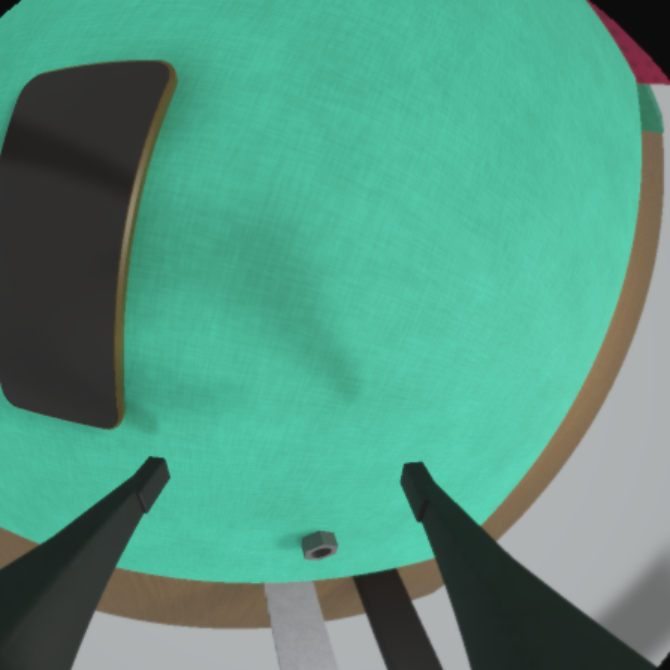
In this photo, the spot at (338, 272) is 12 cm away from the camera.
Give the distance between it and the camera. 12 cm
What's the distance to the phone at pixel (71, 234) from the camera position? 7.1 cm
